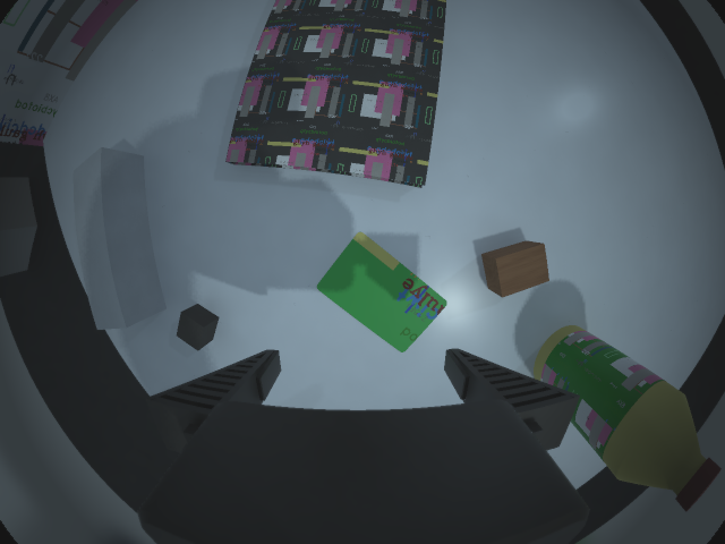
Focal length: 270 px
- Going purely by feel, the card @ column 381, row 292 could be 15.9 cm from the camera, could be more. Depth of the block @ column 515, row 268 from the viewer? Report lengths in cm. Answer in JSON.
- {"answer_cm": 16.6}
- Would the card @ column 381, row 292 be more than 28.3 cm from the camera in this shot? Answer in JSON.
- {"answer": false}
